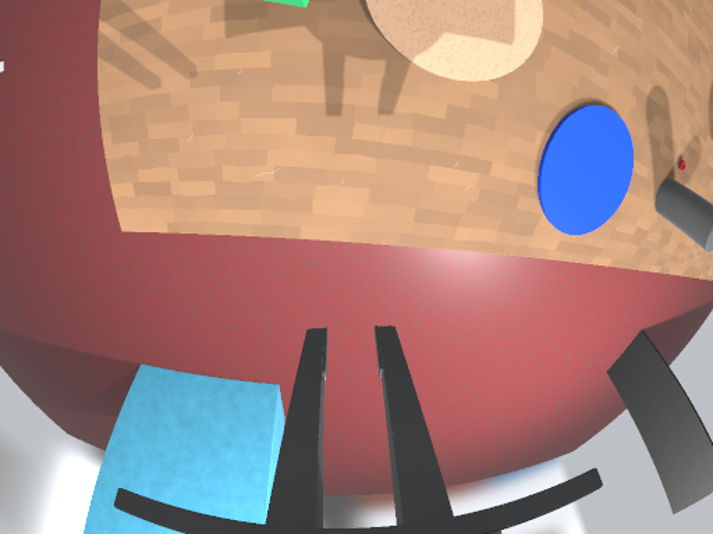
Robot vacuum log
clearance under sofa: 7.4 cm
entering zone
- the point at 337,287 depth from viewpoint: 108 cm
